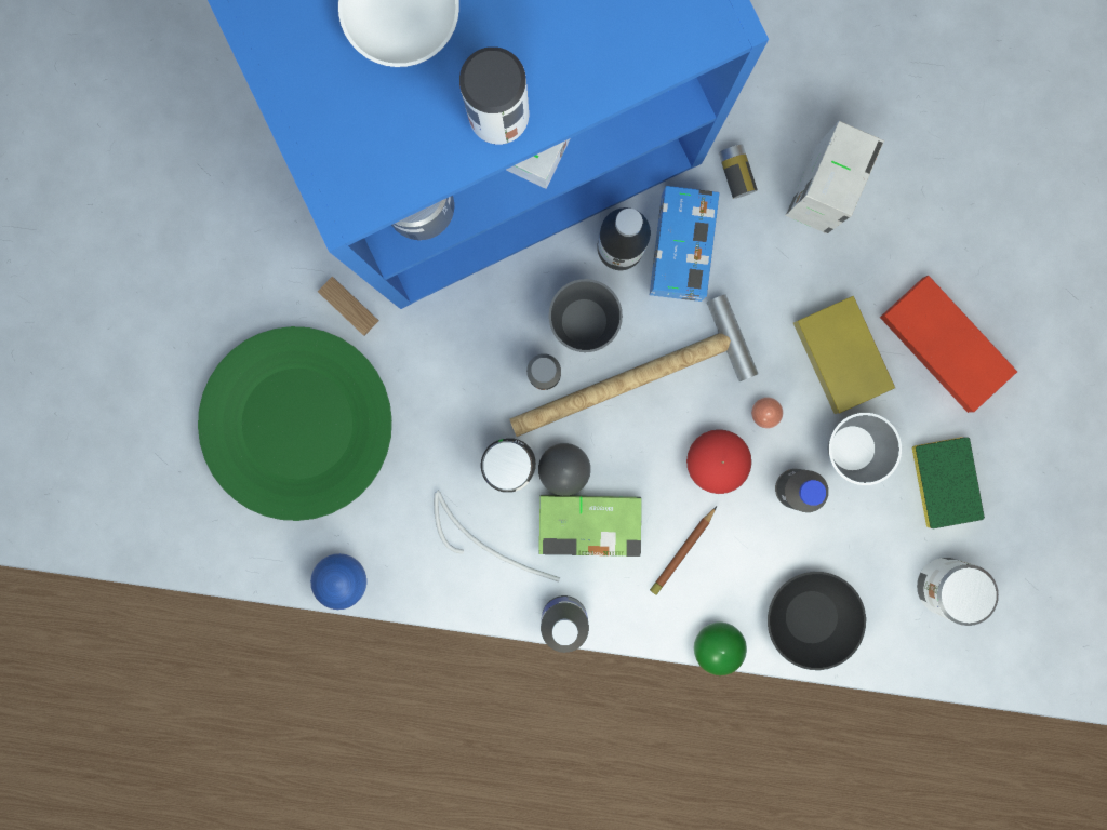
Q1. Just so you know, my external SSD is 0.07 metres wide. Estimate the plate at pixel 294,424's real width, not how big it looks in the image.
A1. around 0.24 metres

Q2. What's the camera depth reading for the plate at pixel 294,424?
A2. around 1.9 metres

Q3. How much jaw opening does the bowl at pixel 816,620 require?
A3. around 0.12 metres

